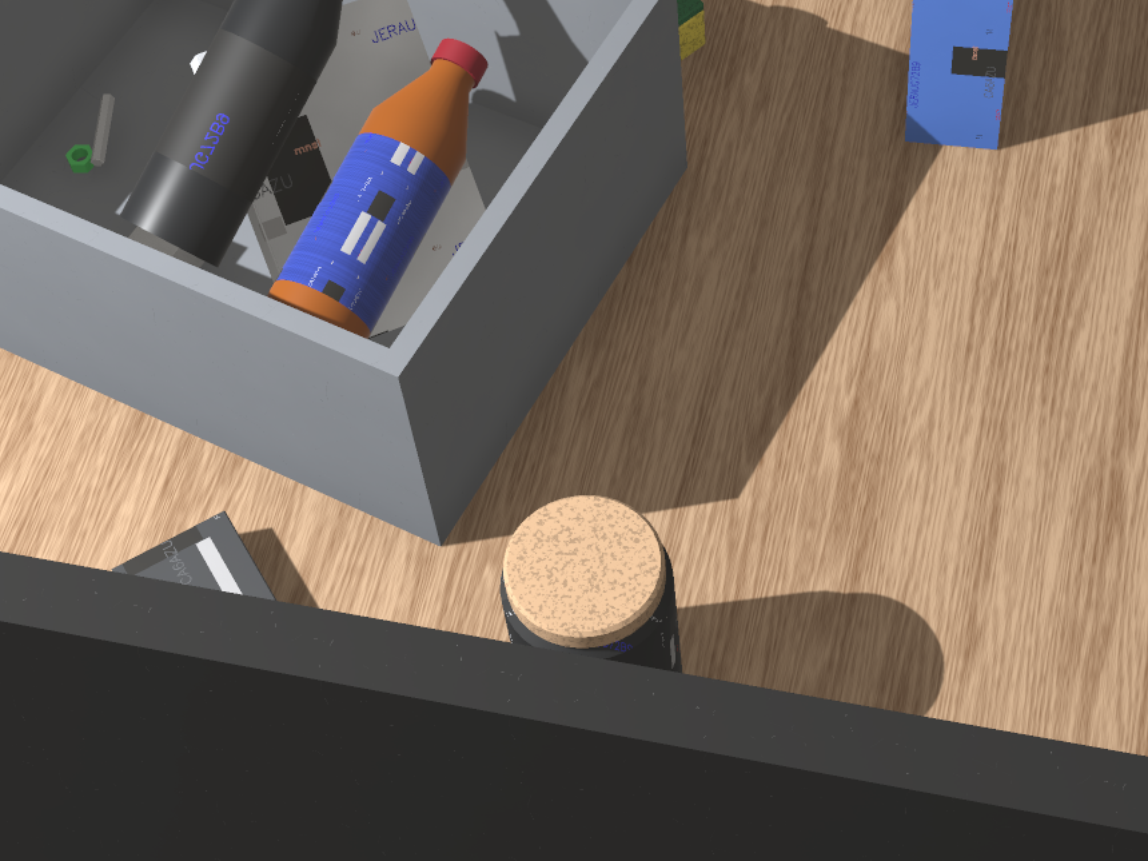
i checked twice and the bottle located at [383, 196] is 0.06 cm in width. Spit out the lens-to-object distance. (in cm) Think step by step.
0.06 cm can't be right, so I'll go by the picture.
Physical span: about 5.8 cm
Edge pixels: (345, 158), (438, 209)
Apparent span = sqrt((438 - 345)^2 + (209 - 158)^2) = 106 px
Focal length: about 2340 px
Depth = focal length * physical span / apparent span = 2340 * 5.8 / 106 = 128.0 cm
